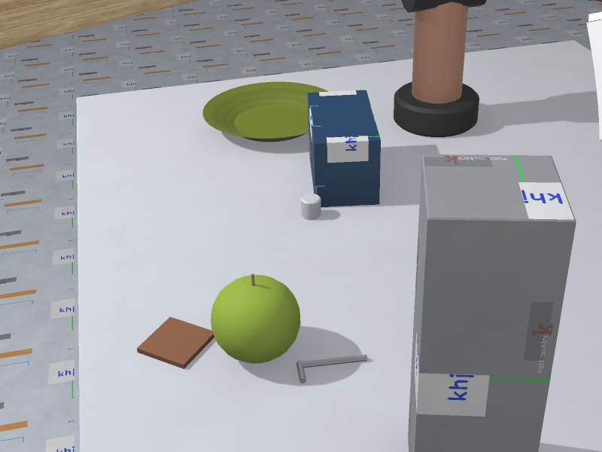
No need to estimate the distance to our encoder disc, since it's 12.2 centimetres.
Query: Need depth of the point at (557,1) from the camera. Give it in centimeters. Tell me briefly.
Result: Approximately 420.7 centimetres.
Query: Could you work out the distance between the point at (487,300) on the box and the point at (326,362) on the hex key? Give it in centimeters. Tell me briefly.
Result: Roughly 23.5 centimetres in a straight line.
